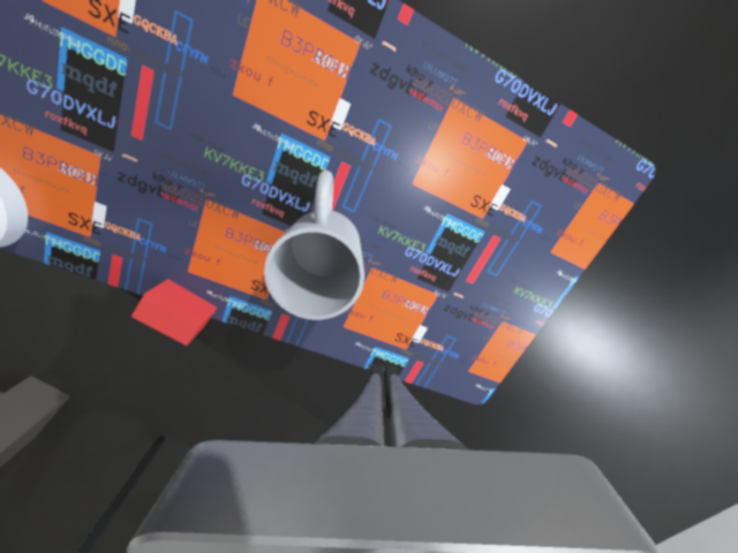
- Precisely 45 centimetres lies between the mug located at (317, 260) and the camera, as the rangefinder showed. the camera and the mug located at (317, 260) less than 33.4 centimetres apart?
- No
